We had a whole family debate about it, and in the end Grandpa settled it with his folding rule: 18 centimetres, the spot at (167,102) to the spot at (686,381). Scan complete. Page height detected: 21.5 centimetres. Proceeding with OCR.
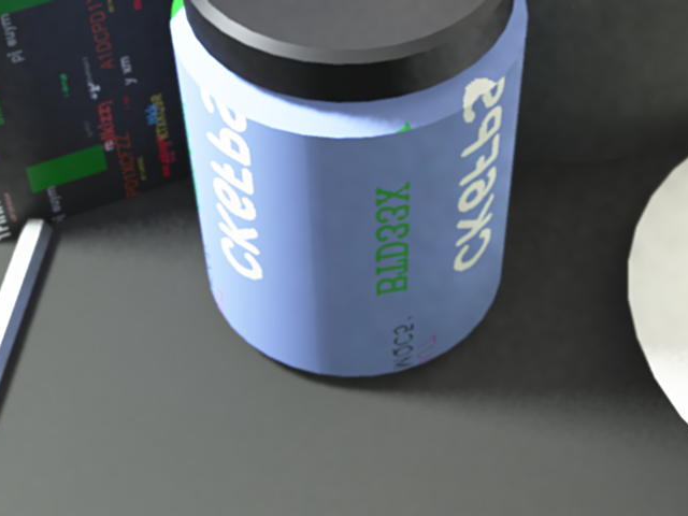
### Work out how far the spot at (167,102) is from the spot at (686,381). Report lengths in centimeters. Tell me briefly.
I get 18 centimetres.

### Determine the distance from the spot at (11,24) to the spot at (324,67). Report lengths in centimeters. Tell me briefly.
Straight line: 11.8 centimetres.

